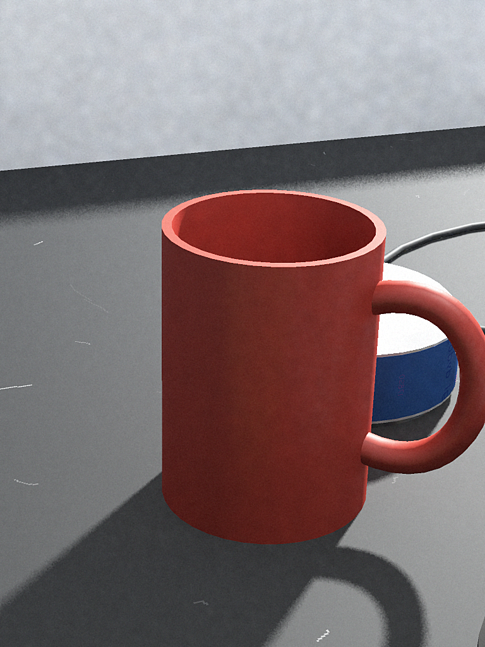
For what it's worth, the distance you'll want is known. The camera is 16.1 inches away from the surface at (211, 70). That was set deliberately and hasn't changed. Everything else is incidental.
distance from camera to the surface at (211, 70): 16.1 inches.
